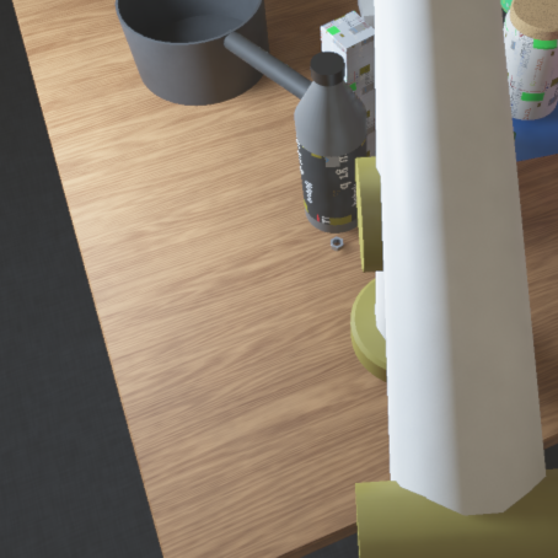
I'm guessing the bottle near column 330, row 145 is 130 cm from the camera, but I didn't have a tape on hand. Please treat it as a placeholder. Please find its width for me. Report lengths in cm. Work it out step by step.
Depth ≈ 70.0 cm
Opposite edges: (298, 142), (366, 142)
Apparent size = 366 − 298 = 68 px
Focal length ≈ 750 px
Real size = depth × apparent size ÷ focal length = 70.0 × 68 ÷ 750 = 6.3 cm
